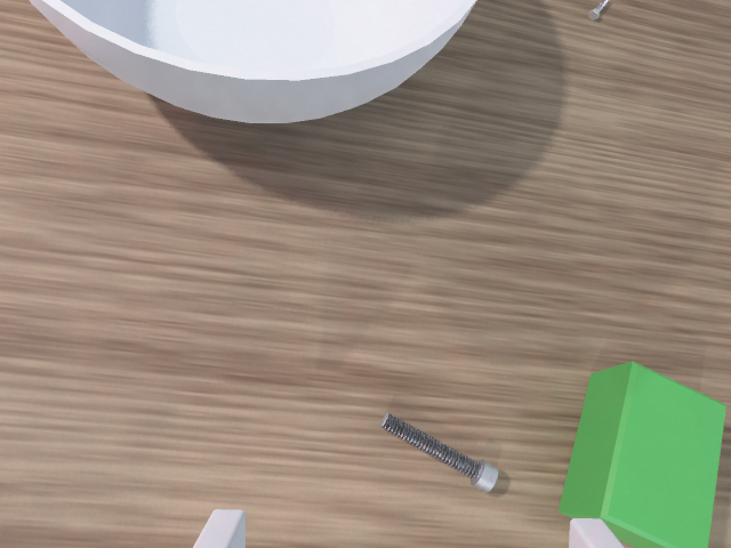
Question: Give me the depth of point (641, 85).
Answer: Roughly 26.2 centimeters.

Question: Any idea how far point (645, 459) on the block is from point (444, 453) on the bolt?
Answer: Roughly 6.2 centimeters.

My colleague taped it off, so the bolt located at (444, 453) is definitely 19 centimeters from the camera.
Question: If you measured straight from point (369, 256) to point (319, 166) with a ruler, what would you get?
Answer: Roughly 4.6 centimeters.

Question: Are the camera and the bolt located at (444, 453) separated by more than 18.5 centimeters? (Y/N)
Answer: Y.

